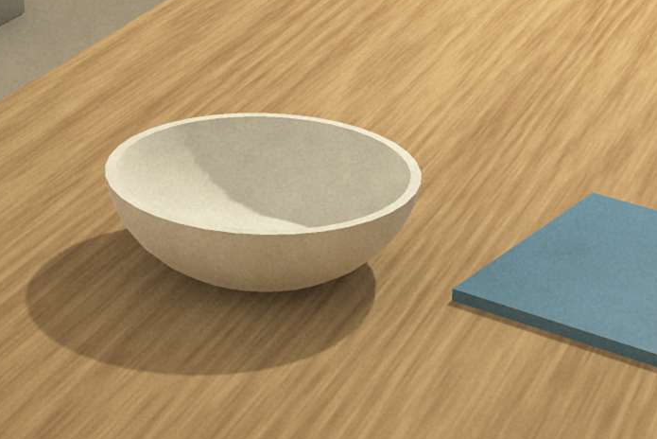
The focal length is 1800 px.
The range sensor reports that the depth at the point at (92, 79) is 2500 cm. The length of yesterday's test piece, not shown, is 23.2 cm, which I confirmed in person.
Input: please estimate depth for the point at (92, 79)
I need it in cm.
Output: I think there's been a mix-up: it looks like 66.9 cm, not 2500 cm.
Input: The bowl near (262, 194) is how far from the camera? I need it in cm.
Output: Approx. 55.5 cm.
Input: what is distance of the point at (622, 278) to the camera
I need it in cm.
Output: Approx. 52 cm.
